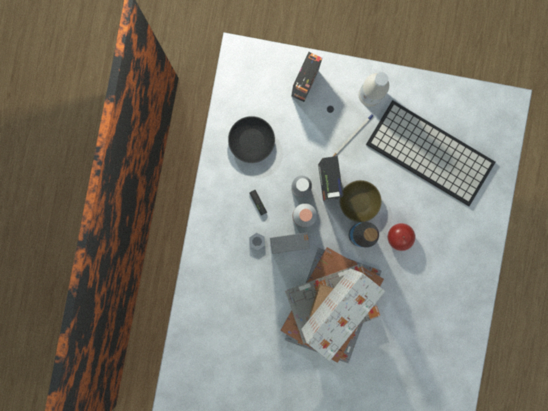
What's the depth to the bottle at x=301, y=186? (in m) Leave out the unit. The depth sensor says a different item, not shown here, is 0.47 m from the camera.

2.15

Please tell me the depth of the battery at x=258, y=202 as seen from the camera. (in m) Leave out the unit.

2.25

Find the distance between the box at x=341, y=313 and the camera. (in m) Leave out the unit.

1.86

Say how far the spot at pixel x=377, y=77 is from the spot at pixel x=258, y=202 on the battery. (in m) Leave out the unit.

0.44

